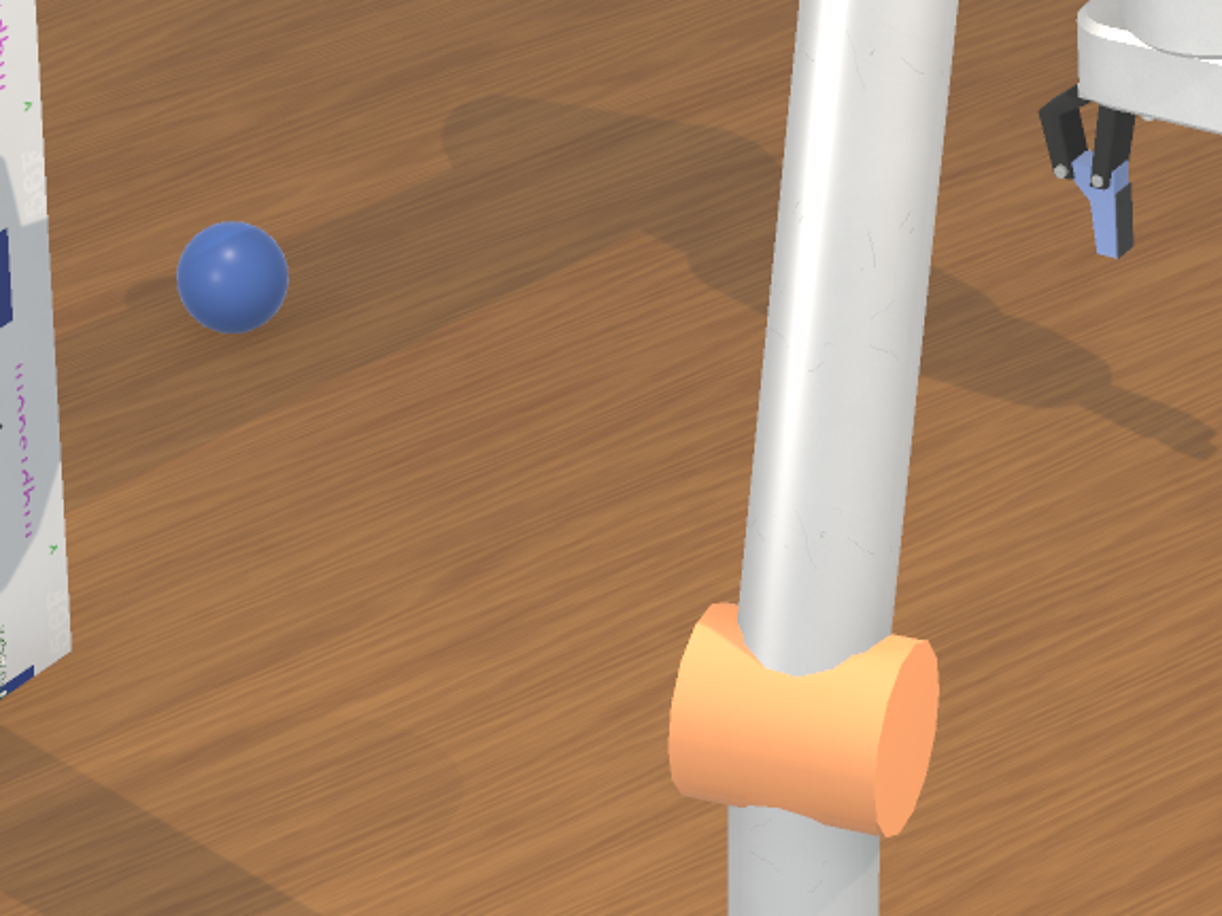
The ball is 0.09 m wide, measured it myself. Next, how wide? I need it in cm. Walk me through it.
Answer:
True size = 9.0 cm, as given
So the width is 9.0 cm.
